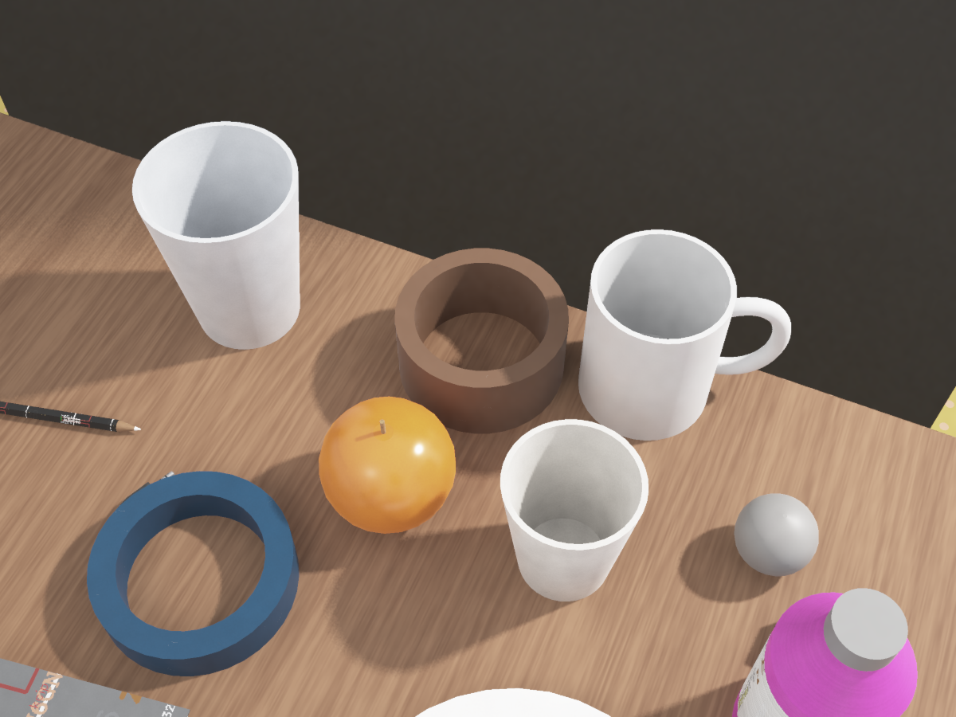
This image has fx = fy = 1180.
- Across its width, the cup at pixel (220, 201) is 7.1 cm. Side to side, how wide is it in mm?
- 71 mm.
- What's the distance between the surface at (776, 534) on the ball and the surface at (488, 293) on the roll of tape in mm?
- ~193 mm.
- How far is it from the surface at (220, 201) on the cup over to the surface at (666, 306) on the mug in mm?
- ~232 mm.
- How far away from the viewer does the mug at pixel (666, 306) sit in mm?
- ~591 mm.
